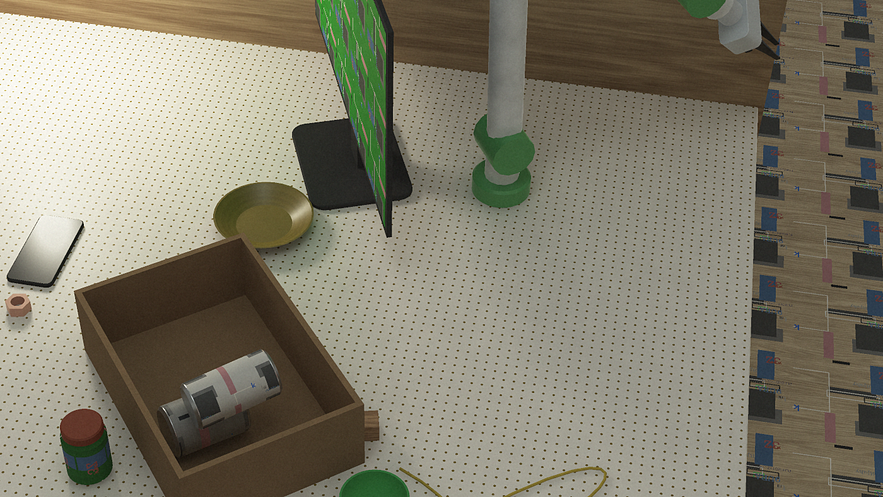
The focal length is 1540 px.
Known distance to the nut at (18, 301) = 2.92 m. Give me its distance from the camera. 2.92 m
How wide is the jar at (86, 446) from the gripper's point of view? roughly 0.08 m
